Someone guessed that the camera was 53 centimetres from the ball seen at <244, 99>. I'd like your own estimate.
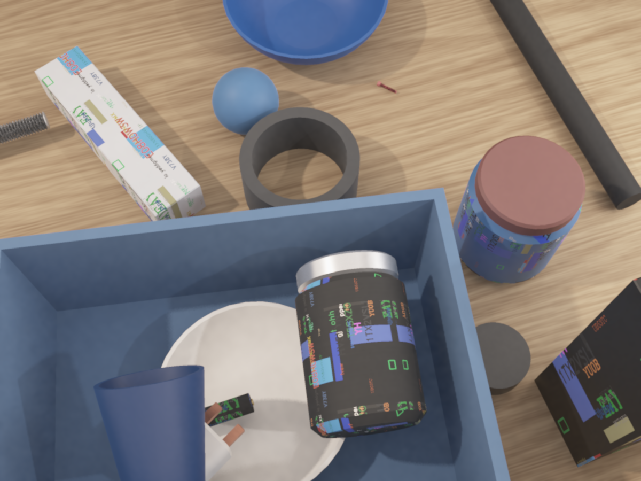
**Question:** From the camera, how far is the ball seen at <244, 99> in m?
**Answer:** About 0.626 m.

